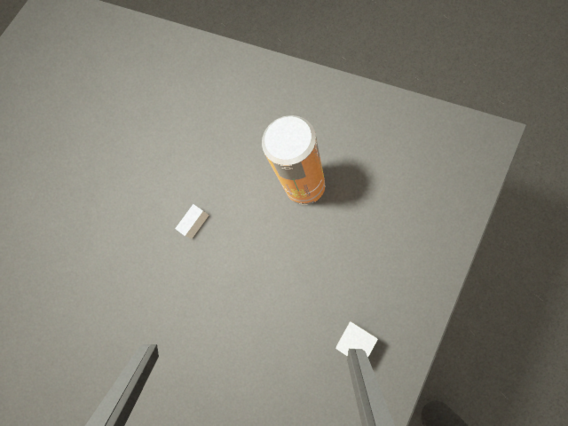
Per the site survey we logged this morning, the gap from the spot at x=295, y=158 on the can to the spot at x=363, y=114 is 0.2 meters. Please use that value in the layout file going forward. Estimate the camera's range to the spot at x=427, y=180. That's 0.416 meters.
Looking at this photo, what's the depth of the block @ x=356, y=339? Depth: 0.351 meters.
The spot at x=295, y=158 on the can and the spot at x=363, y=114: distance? It comes to 0.2 meters.
